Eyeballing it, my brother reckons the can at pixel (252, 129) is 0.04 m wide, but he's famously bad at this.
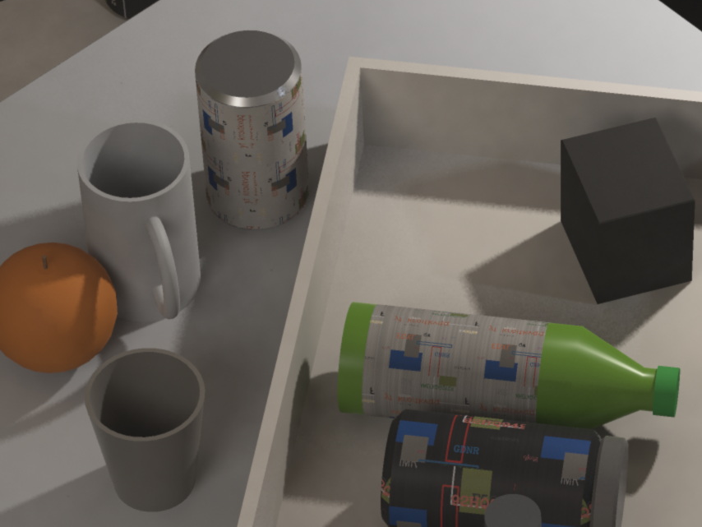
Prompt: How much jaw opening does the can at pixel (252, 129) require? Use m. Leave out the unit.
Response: 0.06

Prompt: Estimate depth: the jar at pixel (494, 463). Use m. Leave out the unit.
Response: 2.39

